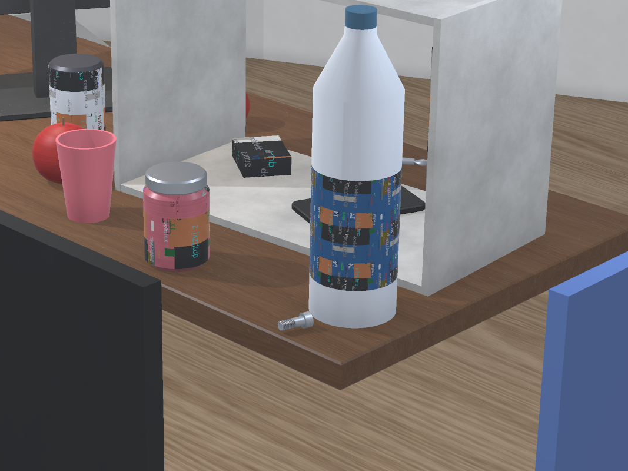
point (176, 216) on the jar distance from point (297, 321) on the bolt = 0.2 metres
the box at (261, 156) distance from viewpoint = 2.1 metres
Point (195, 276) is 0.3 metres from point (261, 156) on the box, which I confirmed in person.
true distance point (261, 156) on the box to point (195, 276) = 0.3 metres
